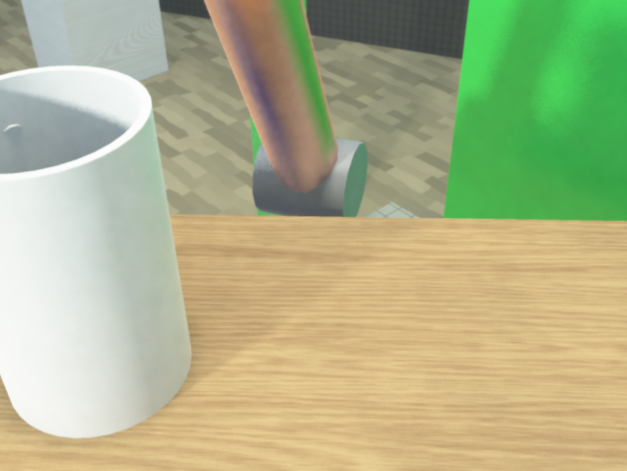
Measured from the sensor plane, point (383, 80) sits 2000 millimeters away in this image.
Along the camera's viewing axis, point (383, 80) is 2000 millimeters out.
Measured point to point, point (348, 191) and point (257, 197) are 46 millimeters apart.
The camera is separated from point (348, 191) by 348 millimeters.
